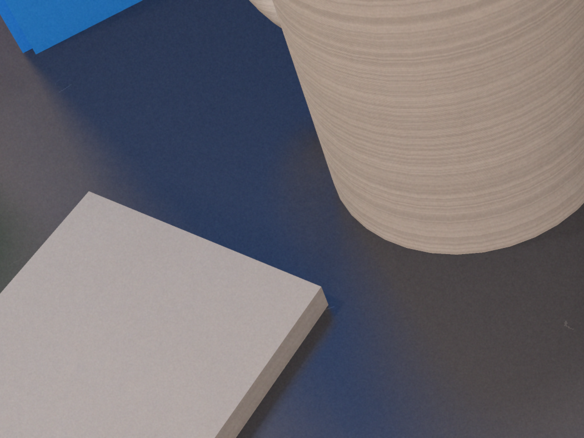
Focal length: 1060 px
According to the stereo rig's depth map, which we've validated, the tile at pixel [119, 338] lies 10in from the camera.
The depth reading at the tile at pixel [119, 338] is 10in.
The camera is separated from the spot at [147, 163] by 11.8in.
